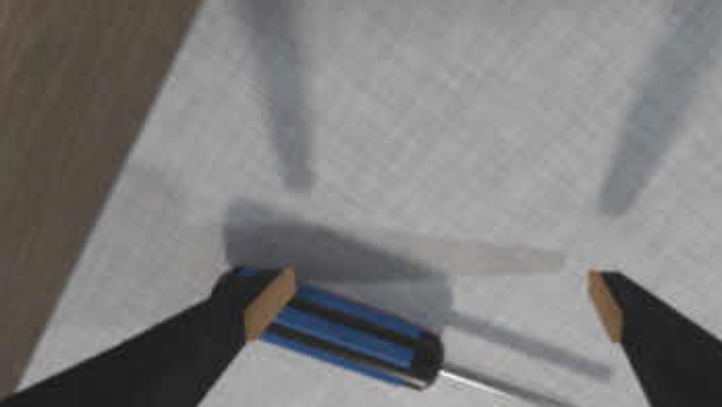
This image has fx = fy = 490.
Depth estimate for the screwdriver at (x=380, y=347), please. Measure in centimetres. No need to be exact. It's roughly 15 centimeters from the lens.
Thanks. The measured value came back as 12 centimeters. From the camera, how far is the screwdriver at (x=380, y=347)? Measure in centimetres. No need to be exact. It's 12 centimeters.
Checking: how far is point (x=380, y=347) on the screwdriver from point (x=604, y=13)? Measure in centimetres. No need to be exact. 9 centimeters
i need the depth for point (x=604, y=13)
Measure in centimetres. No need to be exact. 9 centimeters.
